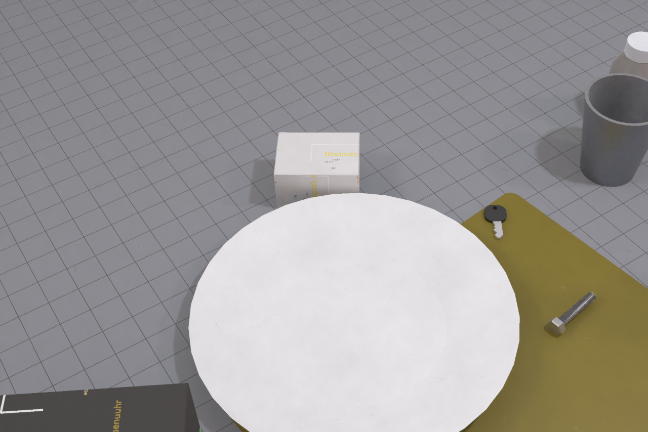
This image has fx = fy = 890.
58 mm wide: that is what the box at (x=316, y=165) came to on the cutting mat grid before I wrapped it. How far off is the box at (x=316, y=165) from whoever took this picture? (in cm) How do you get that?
True size ≈ 5.8 cm (your figure)
Opposite edges: (274, 170), (359, 170)
Size in pixels = 359 - 274 = 85 px
Depth = focal length * true size / size in pixels = 890 * 5.8 / 85 = 60.7 cm
